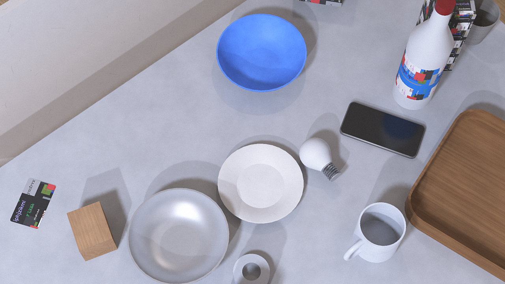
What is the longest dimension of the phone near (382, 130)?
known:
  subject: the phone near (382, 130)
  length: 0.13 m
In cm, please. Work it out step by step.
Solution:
Real size = 13.0 cm (your figure)
Answer: 13.0 cm
